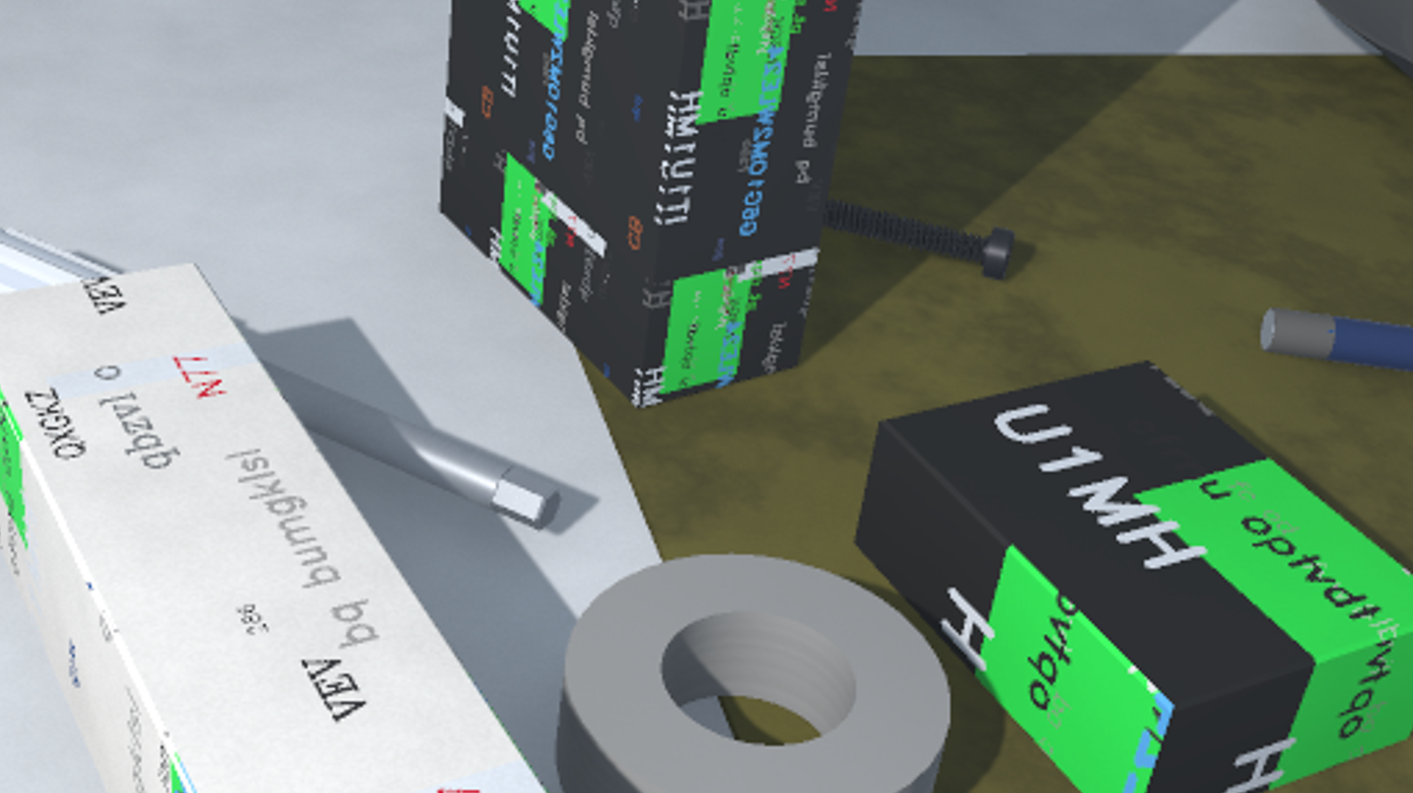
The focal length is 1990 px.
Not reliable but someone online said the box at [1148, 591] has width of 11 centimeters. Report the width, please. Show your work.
Depth ≈ 36.1 cm
Edge pixels: (989, 397), (1328, 767)
Span in the image = sqrt((1328 - 989)^2 + (767 - 397)^2) = 502 px
Actual span = depth * span in the image / focal length = 36.1 * 502 / 1990 = 9.1 cm
